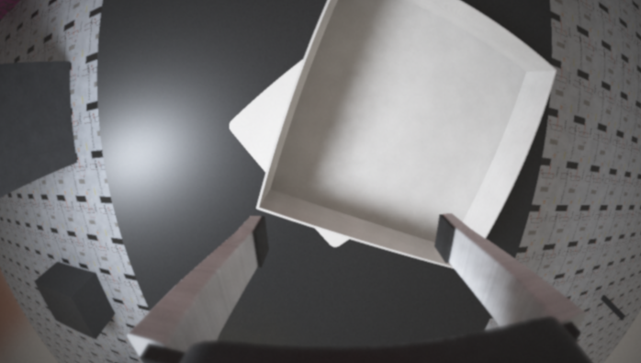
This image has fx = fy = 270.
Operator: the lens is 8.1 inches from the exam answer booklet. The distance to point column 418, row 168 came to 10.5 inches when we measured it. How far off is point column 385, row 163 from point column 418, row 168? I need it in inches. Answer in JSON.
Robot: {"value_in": 1.4}
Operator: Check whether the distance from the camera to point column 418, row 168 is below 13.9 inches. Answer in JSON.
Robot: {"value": true}
